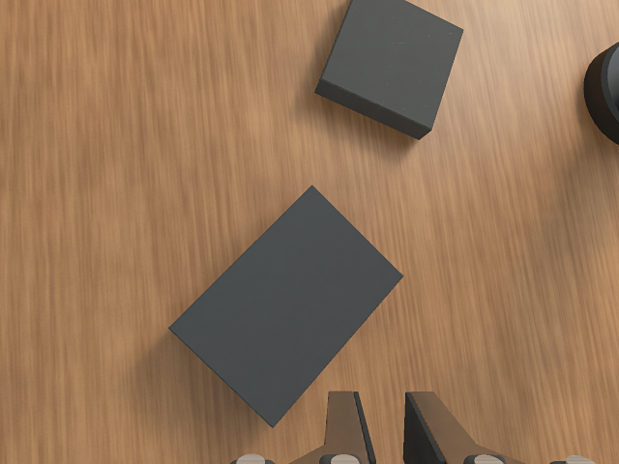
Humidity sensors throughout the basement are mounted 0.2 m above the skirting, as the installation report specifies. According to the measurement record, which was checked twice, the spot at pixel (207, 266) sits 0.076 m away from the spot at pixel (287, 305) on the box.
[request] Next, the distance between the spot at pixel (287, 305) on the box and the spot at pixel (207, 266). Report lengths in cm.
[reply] 7.6
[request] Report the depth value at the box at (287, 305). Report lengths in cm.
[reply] 32.2
